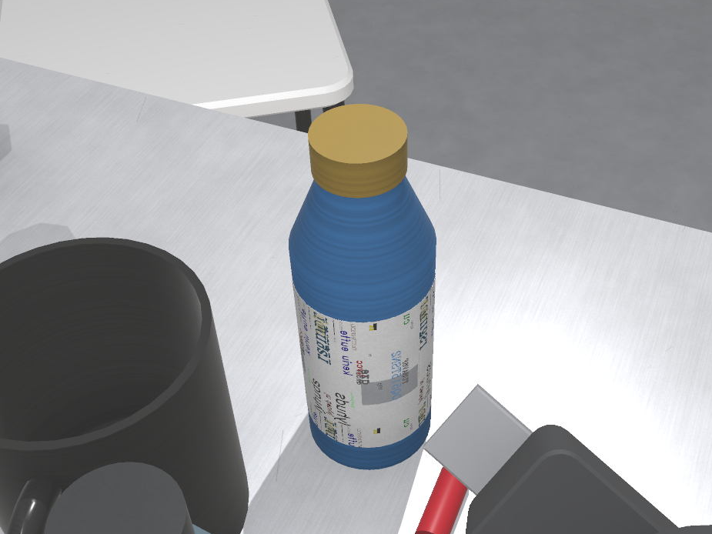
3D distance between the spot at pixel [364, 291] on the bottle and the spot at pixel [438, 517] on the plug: 95mm
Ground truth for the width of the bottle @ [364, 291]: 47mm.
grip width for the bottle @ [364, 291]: 47mm
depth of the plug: 344mm
